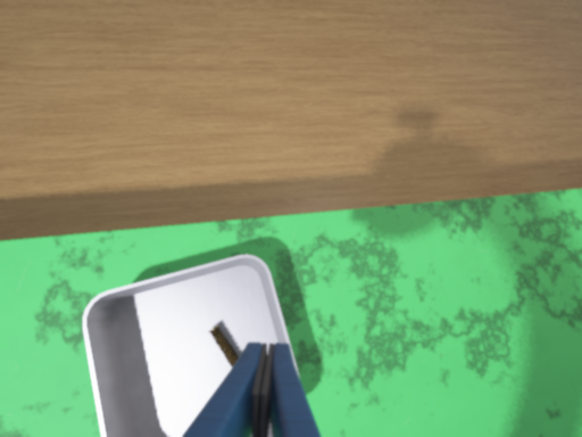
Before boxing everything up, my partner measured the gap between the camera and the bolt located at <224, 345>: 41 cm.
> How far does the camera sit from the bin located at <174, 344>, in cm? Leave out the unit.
41.7
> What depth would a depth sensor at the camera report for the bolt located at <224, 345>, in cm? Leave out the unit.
41
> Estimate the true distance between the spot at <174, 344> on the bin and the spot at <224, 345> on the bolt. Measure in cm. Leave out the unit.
6.2
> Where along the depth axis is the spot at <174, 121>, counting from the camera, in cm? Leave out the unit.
138.1
